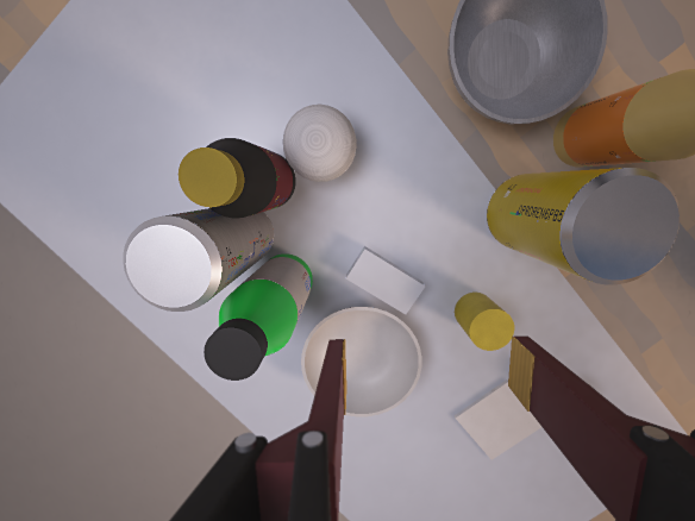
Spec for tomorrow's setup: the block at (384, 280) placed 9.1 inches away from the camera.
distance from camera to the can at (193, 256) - 7.3 inches
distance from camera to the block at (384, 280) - 12.1 inches
